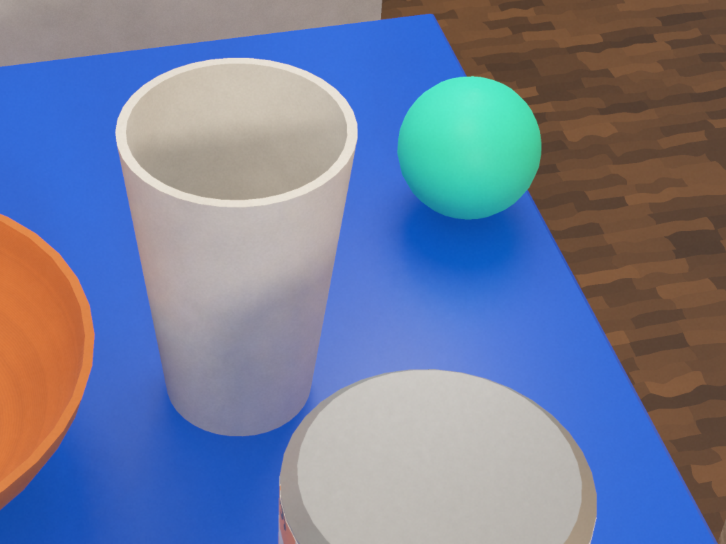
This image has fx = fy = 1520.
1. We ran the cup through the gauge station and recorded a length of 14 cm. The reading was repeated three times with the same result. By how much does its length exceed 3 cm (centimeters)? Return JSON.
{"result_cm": 11}
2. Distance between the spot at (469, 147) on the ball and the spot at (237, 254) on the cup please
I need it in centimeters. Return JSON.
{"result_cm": 16.4}
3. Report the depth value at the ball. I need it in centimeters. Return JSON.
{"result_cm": 62.5}
